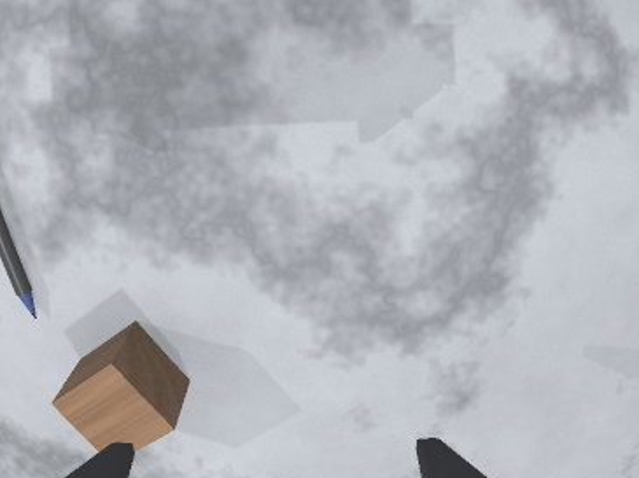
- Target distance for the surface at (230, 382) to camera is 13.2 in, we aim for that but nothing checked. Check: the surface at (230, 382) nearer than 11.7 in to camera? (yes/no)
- yes
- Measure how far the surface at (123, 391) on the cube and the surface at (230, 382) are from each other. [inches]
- 2.1 in
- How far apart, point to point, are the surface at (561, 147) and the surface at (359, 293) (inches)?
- 3.9 in
